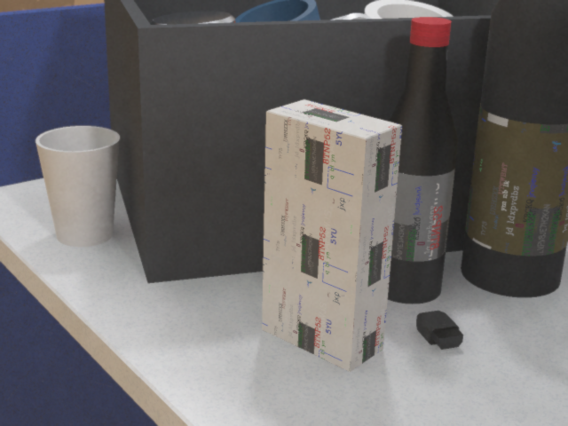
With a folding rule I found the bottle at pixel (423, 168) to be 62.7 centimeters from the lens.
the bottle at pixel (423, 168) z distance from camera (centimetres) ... 62.7
